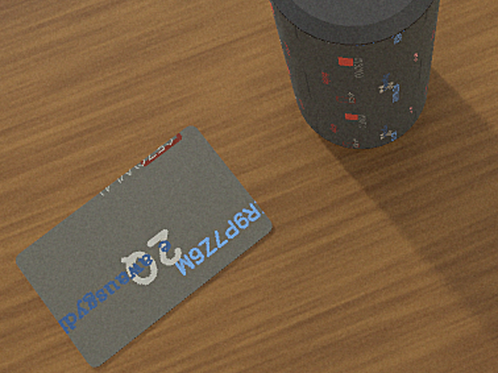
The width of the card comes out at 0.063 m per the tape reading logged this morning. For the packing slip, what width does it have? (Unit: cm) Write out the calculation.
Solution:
True span = 6.3 cm (from the question)
Answer: 6.3 cm
